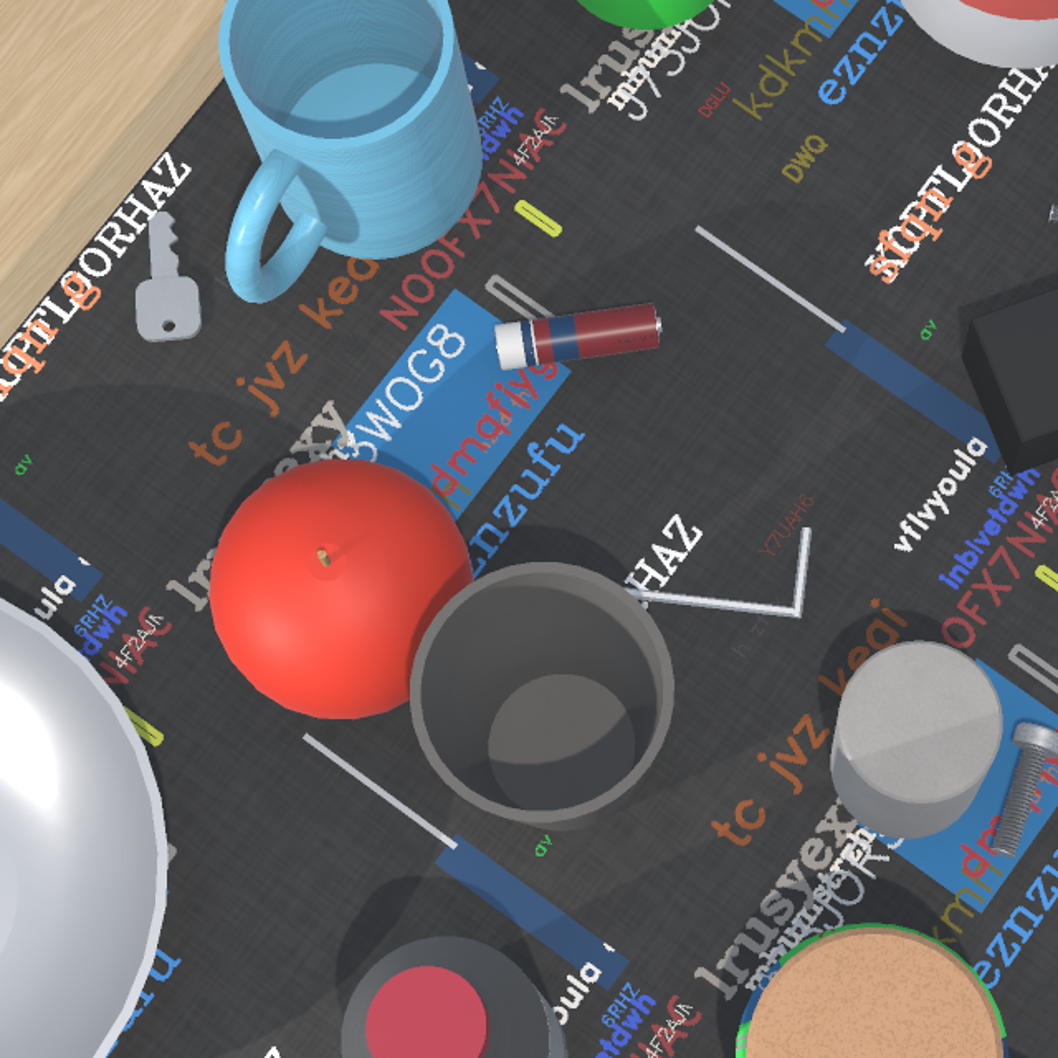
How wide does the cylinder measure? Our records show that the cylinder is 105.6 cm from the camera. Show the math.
Depth = 105.6 cm (as stated)
Edges: (840, 702), (985, 775)
Span in pixels = √((985 − 840)² + (775 − 702)²) = 162 px
Focal length ≈ 3050 px
Real span = depth × span in pixels / focal length = 105.6 × 162 / 3050 = 5.6 cm
